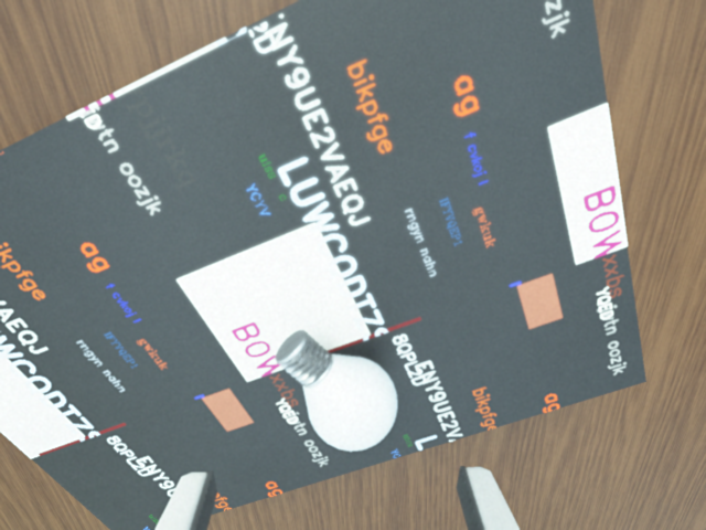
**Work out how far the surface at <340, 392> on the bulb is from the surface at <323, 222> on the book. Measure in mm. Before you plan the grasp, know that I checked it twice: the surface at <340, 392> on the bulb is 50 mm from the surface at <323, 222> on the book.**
50 mm.

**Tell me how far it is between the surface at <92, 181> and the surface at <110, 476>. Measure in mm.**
123 mm.

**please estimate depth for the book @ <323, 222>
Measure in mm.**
125 mm.

